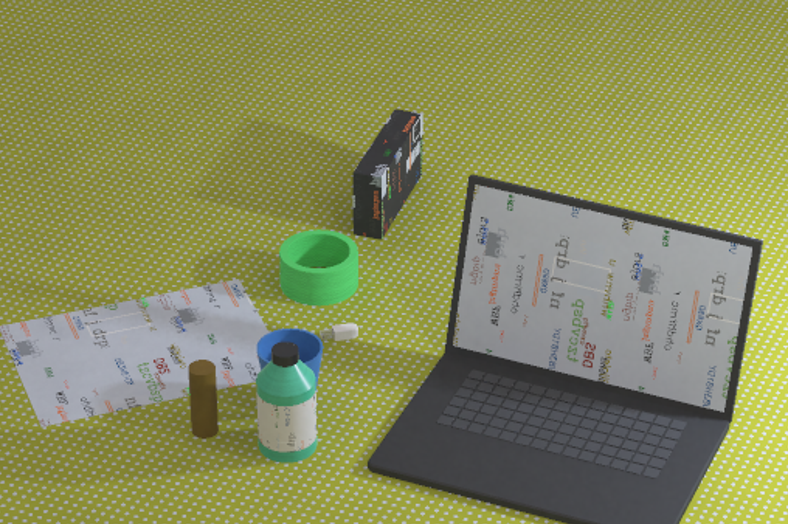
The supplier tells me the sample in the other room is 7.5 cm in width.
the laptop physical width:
35 cm
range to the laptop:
309 cm
